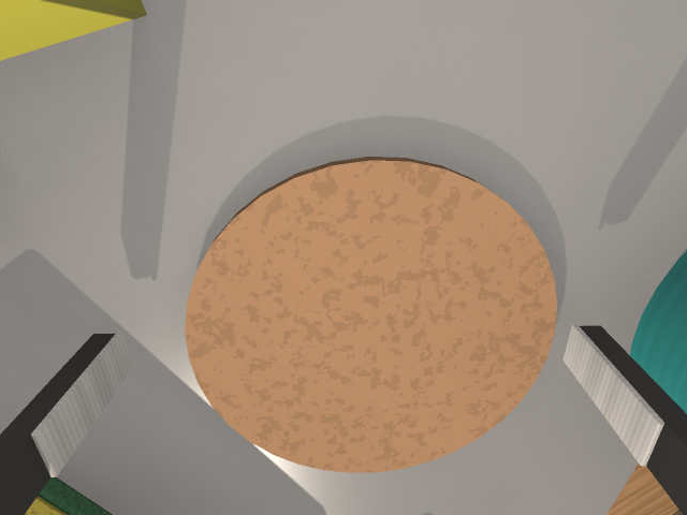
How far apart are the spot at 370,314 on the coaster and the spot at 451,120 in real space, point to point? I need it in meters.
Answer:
0.047 metres
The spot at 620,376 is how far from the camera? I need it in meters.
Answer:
0.075 metres
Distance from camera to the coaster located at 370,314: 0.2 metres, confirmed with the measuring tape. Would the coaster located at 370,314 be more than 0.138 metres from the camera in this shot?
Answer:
yes
